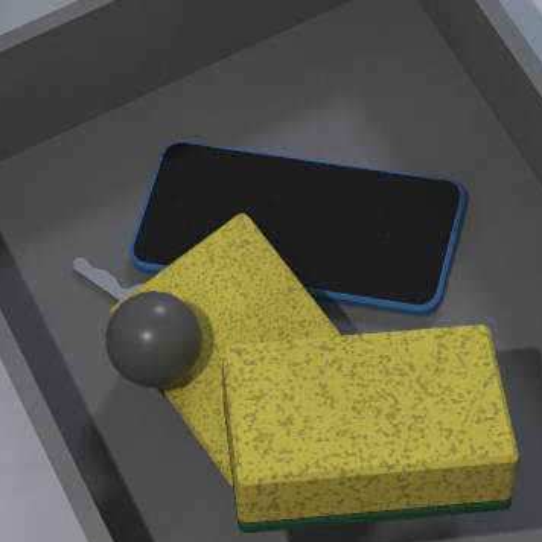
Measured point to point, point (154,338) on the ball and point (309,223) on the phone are 13 centimetres apart.
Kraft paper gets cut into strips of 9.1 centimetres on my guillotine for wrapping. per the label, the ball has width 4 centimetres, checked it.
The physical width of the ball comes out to 4 centimetres.
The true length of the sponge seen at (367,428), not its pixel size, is 11 centimetres.
